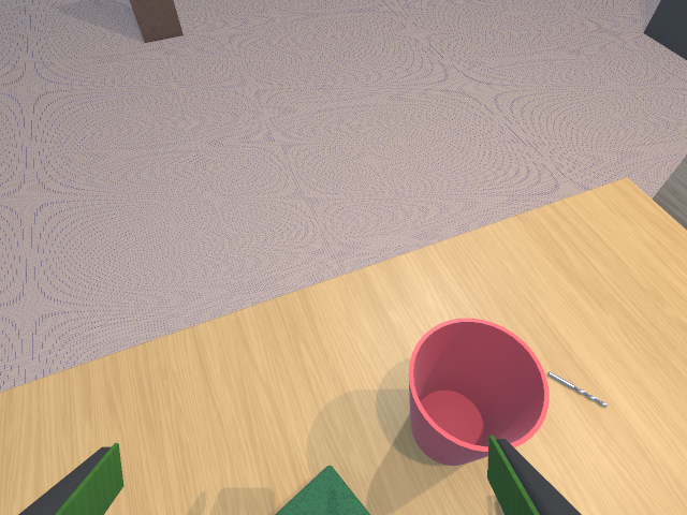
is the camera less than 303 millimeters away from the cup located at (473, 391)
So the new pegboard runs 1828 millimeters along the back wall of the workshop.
Nope
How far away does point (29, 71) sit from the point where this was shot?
Around 1925 millimeters.
